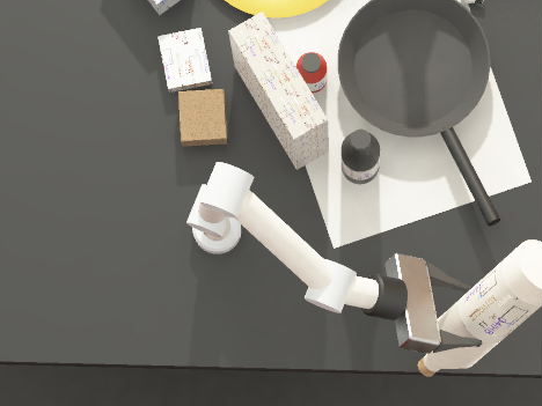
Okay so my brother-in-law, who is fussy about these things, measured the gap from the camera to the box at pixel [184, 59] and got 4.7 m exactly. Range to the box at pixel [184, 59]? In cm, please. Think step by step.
Depth ~ 470.0 cm (your figure)
No estimate is needed, so the answer is 470.0 cm.
